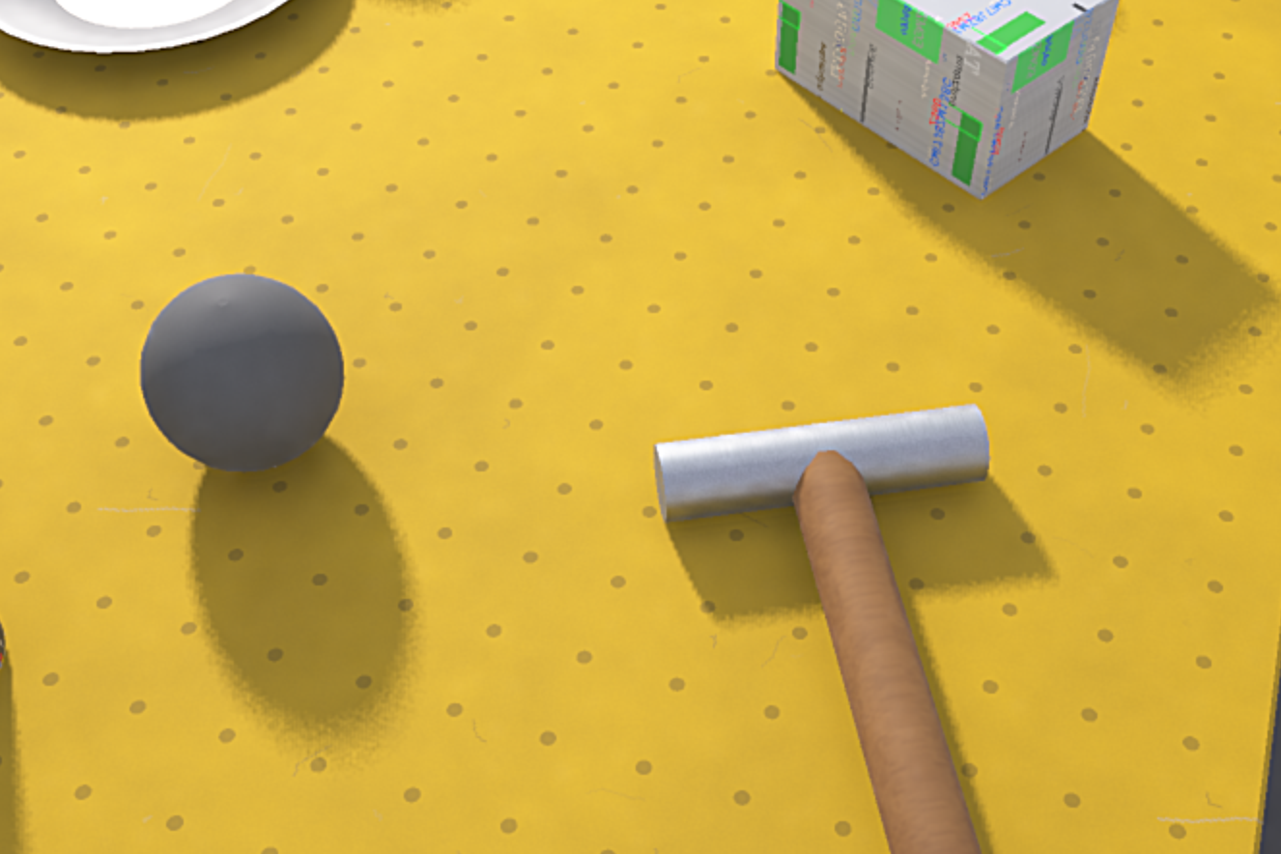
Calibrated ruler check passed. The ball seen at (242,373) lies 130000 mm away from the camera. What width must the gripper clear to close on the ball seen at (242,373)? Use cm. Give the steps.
130000 mm can't be right, so I'll go by the picture.
Distance from the camera ≈ 52.9 cm
Endpoints: (140, 372), (342, 372)
Apparent size = 342 − 140 = 202 px
Focal length ≈ 1610 px
True size = distance from the camera × apparent size / focal length = 52.9 × 202 / 1610 = 6.6 cm
